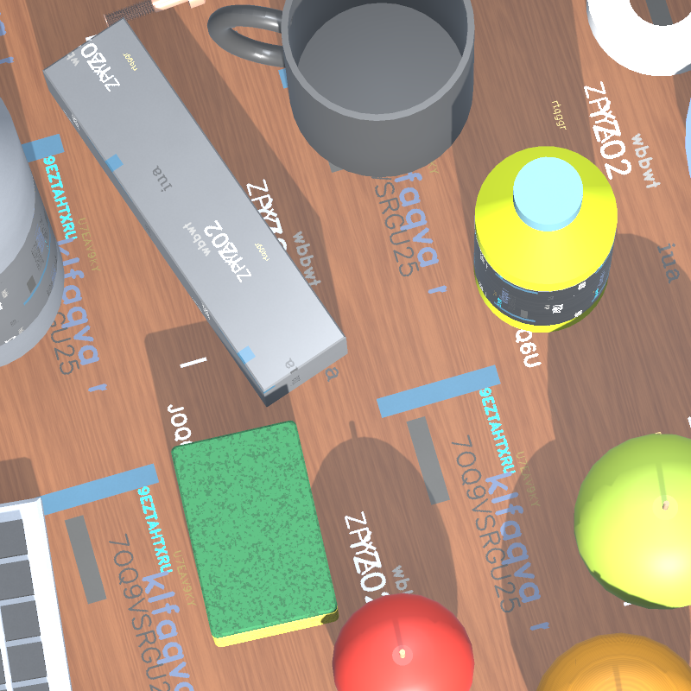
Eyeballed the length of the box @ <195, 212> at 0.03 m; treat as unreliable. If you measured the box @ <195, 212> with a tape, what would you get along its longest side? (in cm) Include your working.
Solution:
Distance from the camera: about 209.6 cm
Opposite edges: (81, 44), (310, 378)
Size in the image = sqrt((310 - 81)^2 + (378 - 44)^2) = 405 px
Focal length: about 4570 px
Real size = distance from the camera * size in the image / focal length = 209.6 * 405 / 4570 = 18.6 cm
